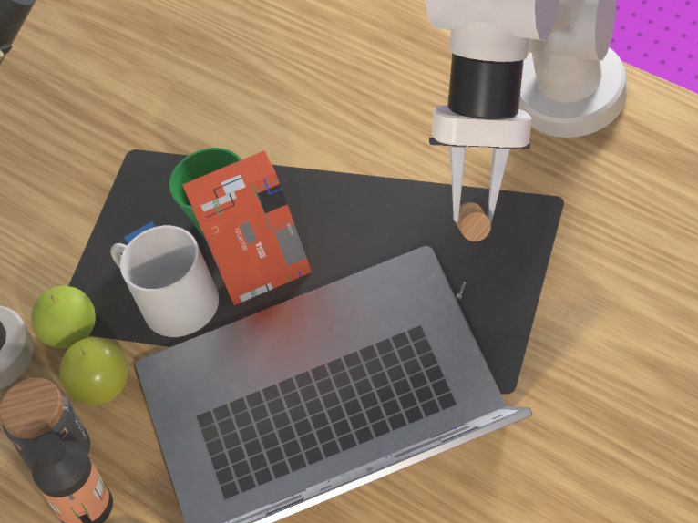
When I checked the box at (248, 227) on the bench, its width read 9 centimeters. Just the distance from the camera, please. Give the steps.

Physical size ~ 9.0 cm (as stated)
Edge pixels: (209, 244), (288, 210)
Size in the image = sqrt((288 - 209)**2 + (244 - 210)**2) = 86 px
Focal length ~ 1870 px
Distance = focal length * physical size / size in the image = 1870 * 9.0 / 86 = 195.7 cm
